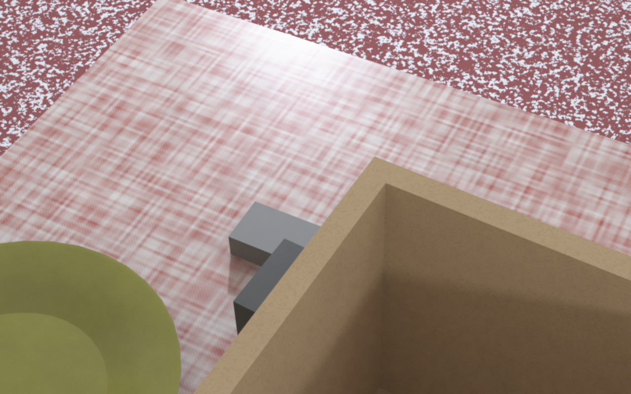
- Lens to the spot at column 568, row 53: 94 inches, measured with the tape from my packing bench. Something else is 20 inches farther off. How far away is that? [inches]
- 114 inches
